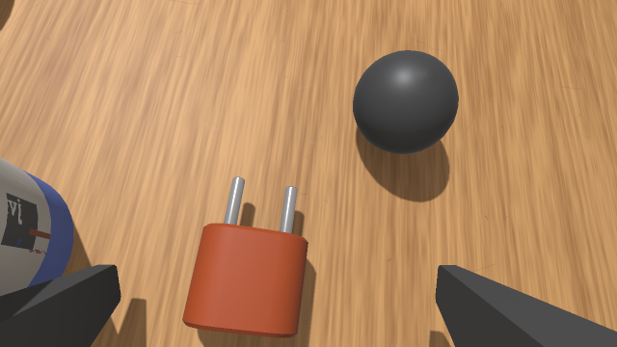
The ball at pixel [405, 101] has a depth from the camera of 113 mm.
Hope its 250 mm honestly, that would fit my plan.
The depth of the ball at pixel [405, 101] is 113 mm.
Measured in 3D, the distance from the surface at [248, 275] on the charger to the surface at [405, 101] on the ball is 76 mm.
